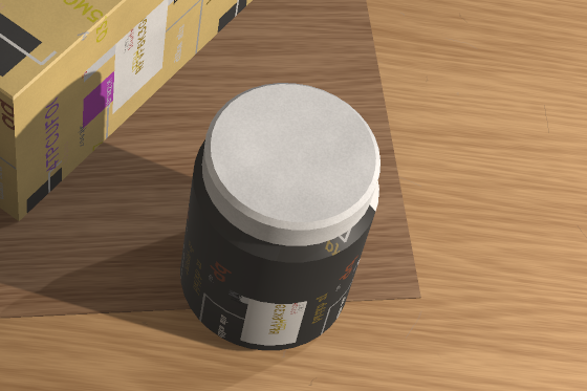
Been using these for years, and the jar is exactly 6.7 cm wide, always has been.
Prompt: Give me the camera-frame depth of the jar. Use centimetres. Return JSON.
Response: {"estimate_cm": 52.7}

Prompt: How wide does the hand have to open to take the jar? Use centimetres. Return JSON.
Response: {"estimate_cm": 6.7}

